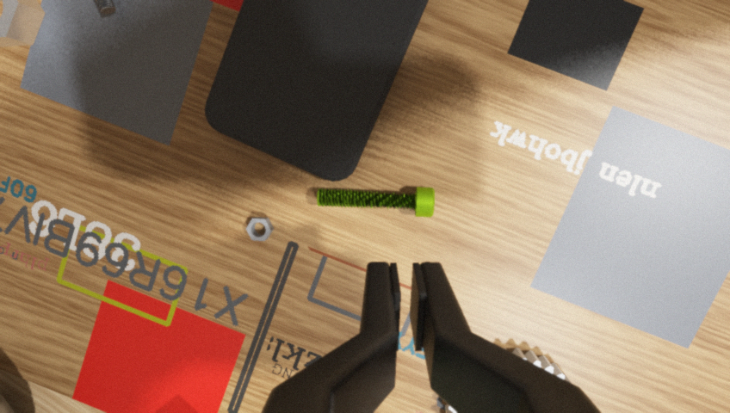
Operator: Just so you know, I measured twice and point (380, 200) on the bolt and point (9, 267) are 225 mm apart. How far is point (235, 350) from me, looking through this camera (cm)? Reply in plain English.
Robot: The z-distance from the camera to point (235, 350) is 25.2 cm.
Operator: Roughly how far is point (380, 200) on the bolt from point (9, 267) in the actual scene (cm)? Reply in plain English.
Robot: The direct distance between point (380, 200) on the bolt and point (9, 267) works out to 22.5 cm.
